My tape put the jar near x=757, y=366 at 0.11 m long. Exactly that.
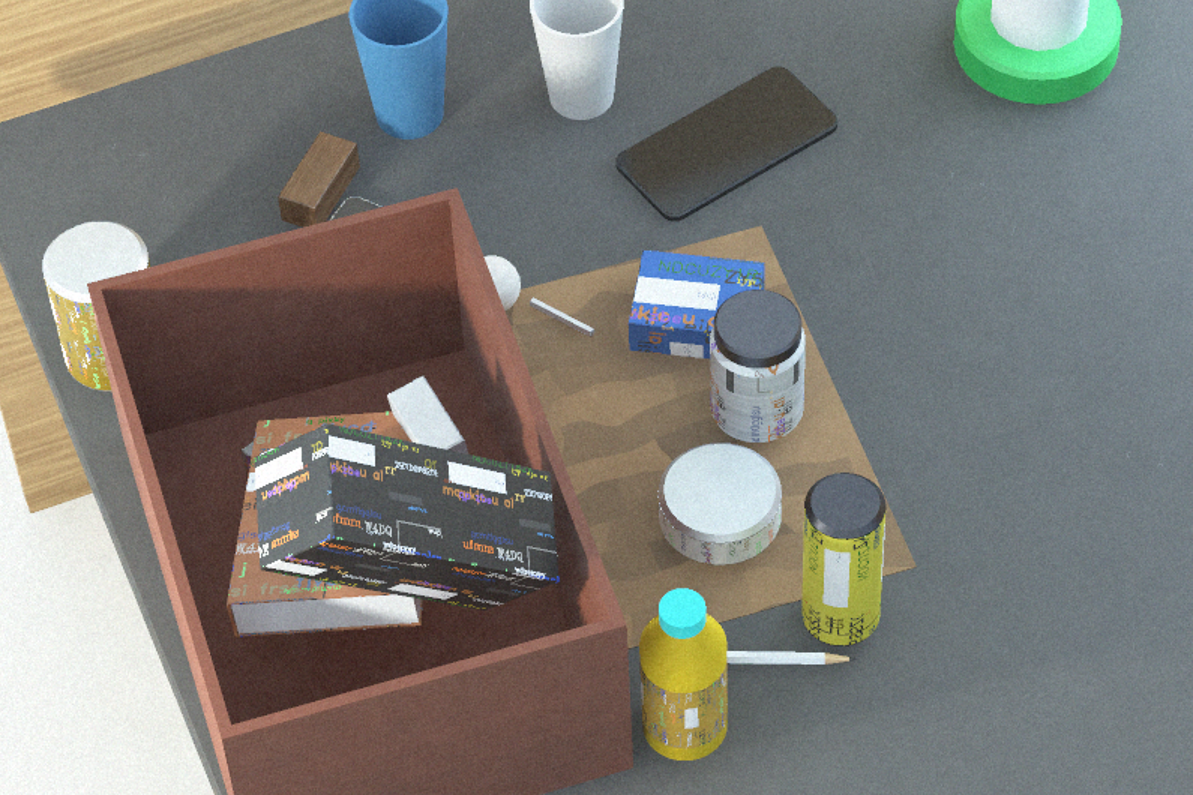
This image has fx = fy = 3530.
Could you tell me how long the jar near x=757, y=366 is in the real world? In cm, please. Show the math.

Physical size = 11.0 cm (your figure)
There's nothing to calculate: the length is 11.0 cm.
